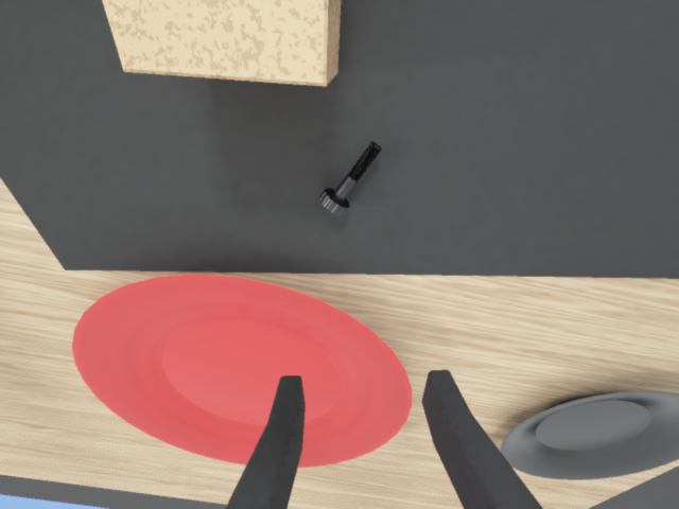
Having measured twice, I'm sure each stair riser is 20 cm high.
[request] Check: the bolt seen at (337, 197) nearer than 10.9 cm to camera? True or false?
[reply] false
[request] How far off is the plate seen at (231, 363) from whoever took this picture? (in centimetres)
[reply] 22.6
